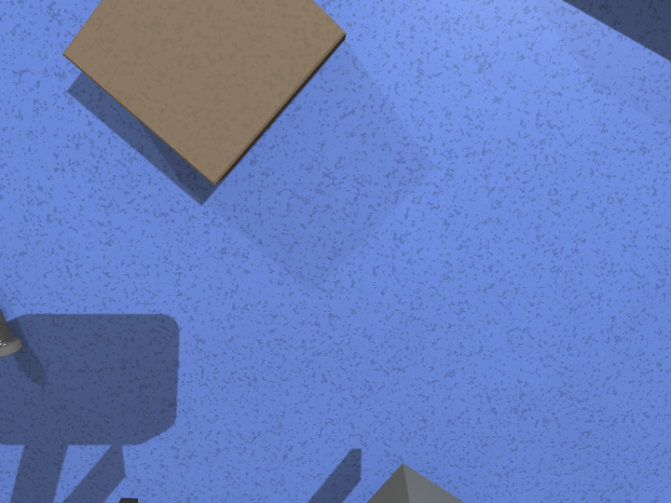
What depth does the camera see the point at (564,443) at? 244 mm
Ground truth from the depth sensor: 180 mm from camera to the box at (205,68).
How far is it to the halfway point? 90 mm
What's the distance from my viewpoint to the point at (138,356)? 239 mm
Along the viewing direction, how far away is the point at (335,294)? 231 mm
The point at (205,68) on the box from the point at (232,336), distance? 111 mm
